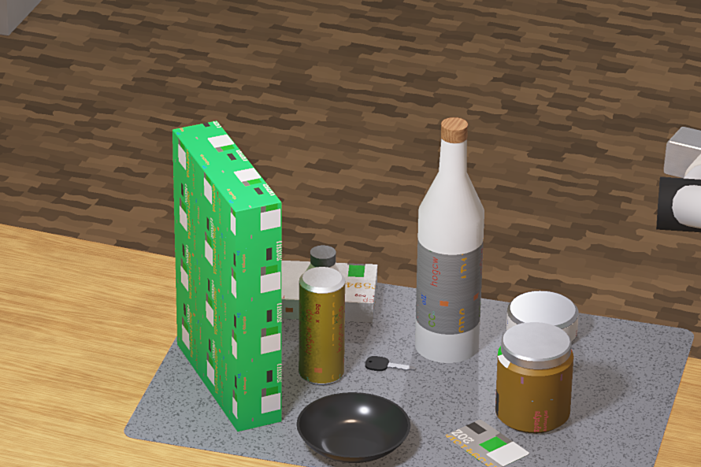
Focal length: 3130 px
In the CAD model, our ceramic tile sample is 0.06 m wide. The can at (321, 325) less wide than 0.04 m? no
